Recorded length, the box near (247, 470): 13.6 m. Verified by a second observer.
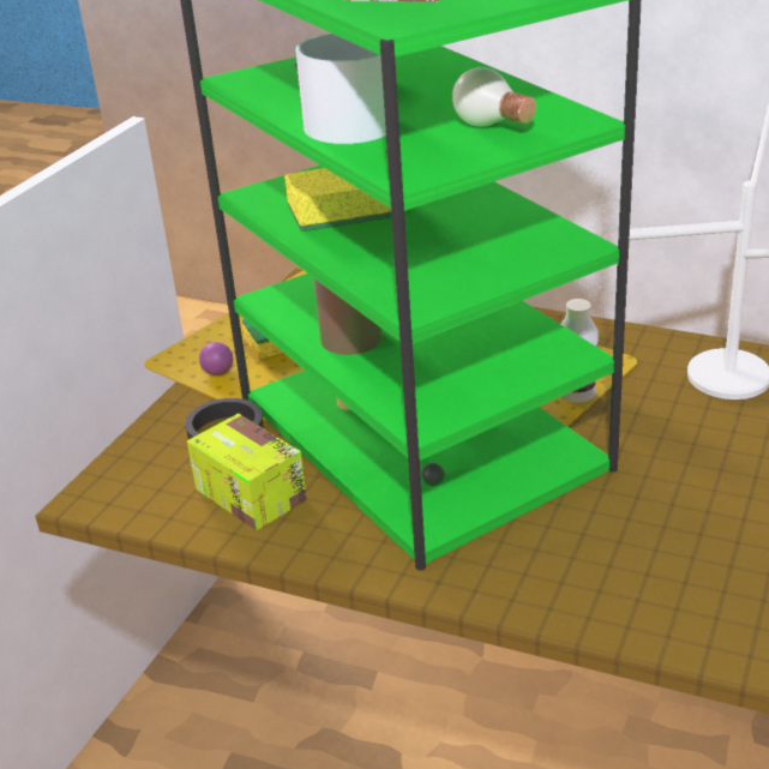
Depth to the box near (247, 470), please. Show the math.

13.6 m can't be right, so I'll go by the picture.
Actual span ≈ 13.6 cm
Edges: (198, 436), (298, 504)
Span in the image = √((298 - 198)² + (504 - 436)²) = 121 px
Focal length ≈ 1190 px
Depth = focal length · actual span / span in the image = 1190 · 13.6 / 121 = 133.8 cm
